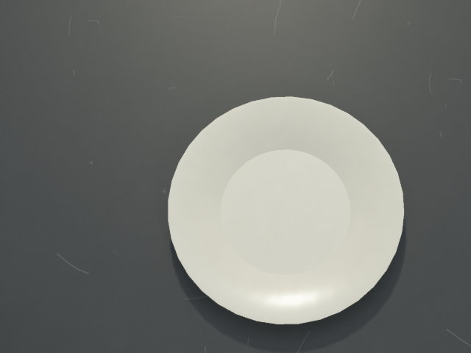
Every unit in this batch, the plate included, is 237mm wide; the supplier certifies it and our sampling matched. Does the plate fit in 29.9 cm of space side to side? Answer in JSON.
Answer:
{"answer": true}
